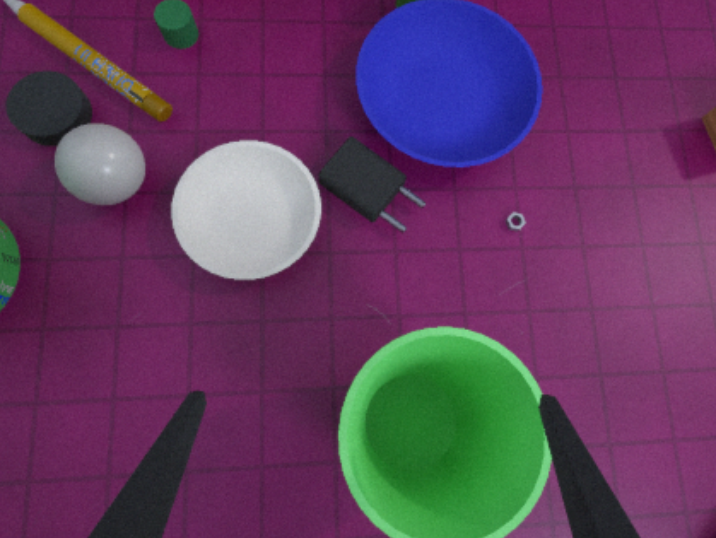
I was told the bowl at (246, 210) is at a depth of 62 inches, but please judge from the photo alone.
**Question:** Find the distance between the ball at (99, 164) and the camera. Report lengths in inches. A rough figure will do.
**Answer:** Looks like 11 inches.

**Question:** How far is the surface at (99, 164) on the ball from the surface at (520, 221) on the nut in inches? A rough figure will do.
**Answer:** The distance is about 9 inches.

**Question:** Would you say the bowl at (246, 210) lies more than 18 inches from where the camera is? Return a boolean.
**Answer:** False

